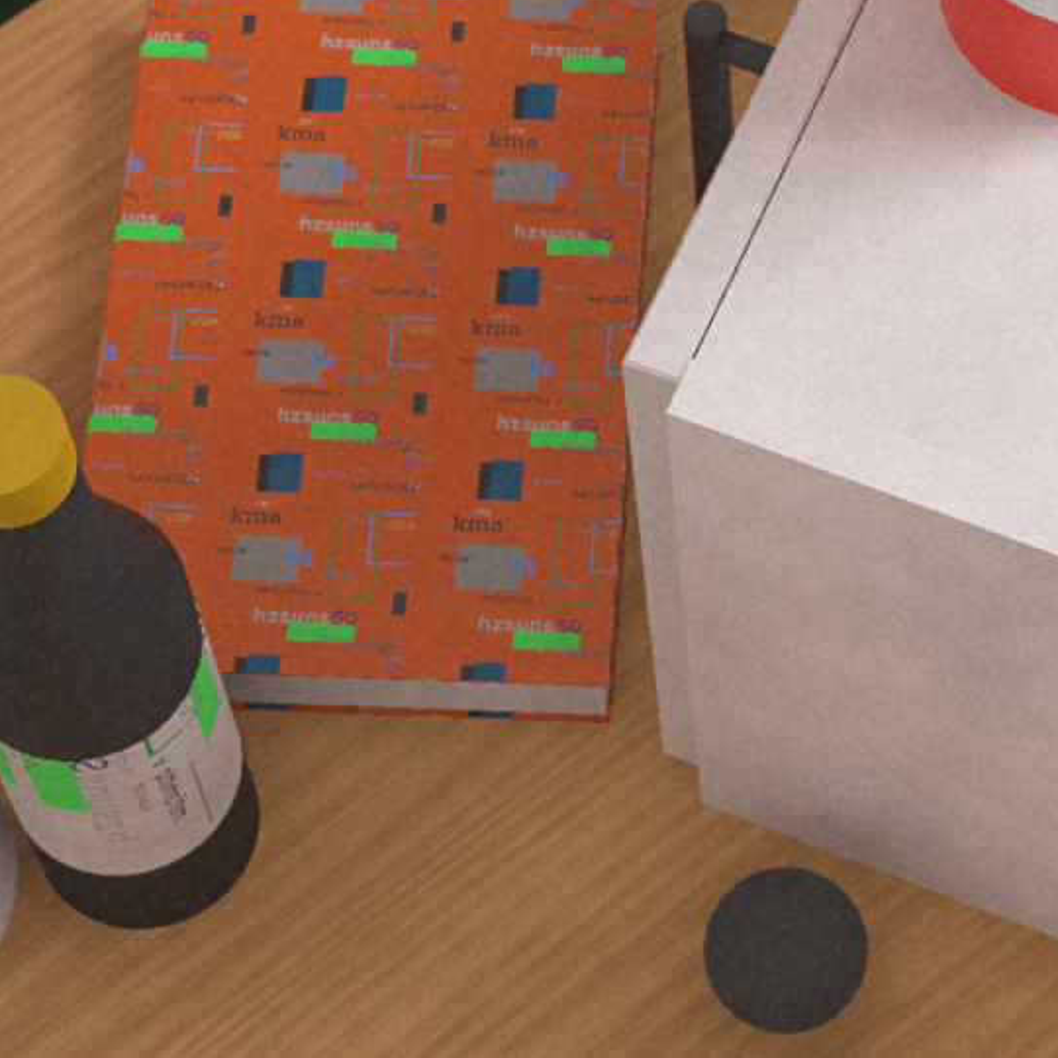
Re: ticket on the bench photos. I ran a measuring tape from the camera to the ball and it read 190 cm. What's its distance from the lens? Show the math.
Depth = 190.0 cm (your figure)
Answer: 190.0 cm
